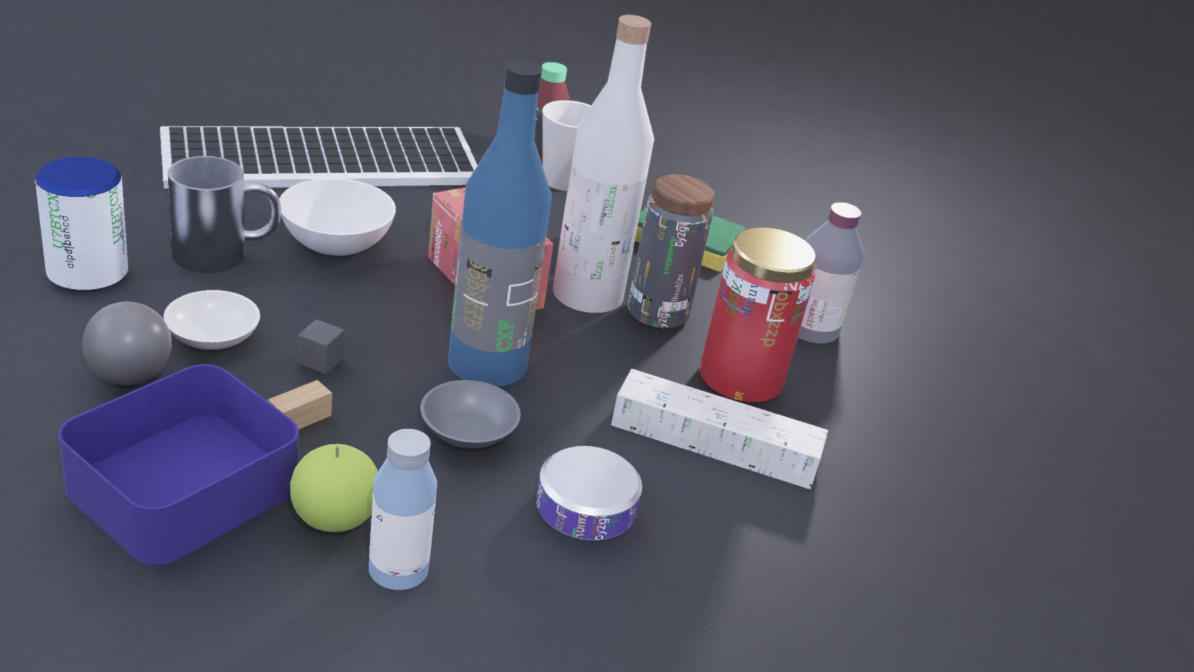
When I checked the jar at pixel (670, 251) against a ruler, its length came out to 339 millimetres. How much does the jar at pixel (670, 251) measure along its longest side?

339 millimetres

